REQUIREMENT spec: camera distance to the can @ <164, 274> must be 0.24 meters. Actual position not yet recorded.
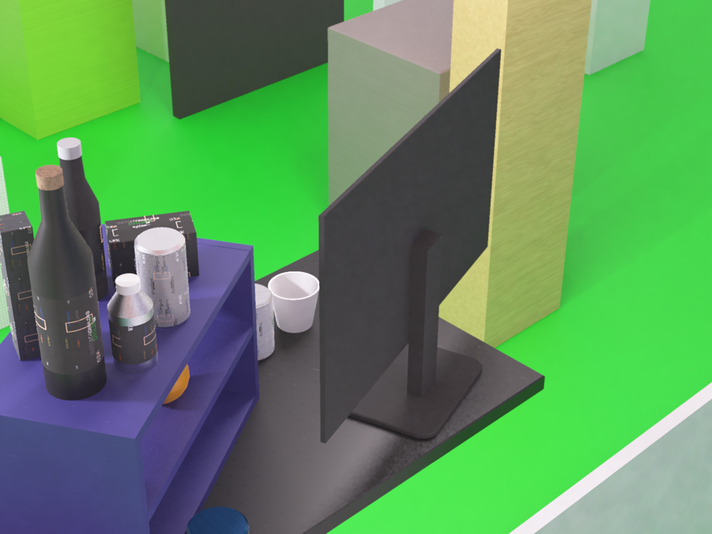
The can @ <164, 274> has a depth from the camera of 1.76 meters.
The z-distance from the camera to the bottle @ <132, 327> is 1.69 meters.
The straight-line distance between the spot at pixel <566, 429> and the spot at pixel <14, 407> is 1.92 meters.
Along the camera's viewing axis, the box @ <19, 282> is 1.69 meters out.
